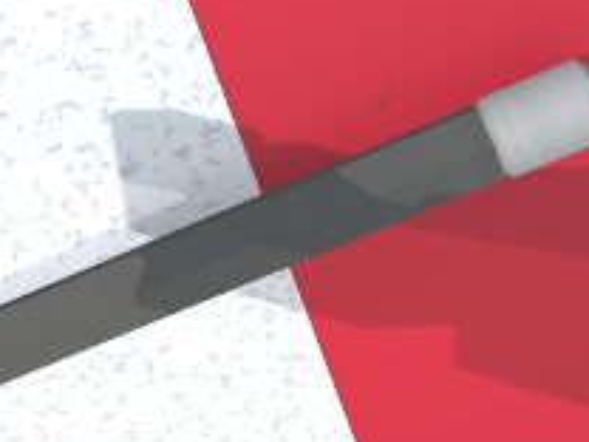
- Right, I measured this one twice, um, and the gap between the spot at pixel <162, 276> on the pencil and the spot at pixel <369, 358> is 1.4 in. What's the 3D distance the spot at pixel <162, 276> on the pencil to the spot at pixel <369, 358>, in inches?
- 1.4 in.
